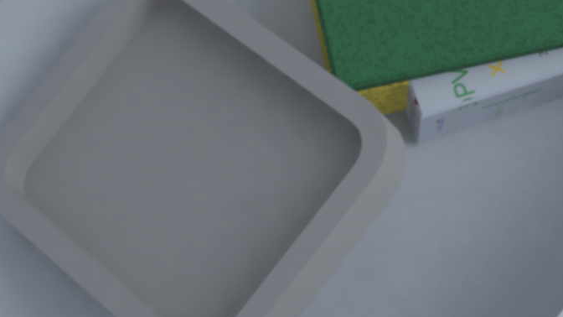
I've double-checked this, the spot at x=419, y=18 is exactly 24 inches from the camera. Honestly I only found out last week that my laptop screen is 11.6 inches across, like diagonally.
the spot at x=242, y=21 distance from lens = 24 inches
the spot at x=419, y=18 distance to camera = 24 inches
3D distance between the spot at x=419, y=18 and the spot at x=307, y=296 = 4 inches
